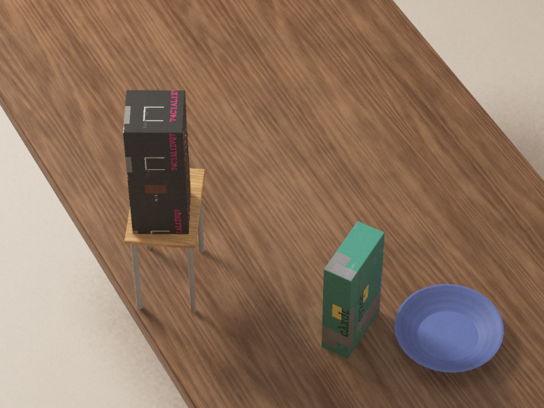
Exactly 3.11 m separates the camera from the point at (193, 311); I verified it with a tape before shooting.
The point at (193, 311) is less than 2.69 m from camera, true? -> No.
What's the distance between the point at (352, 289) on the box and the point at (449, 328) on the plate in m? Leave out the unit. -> 0.24
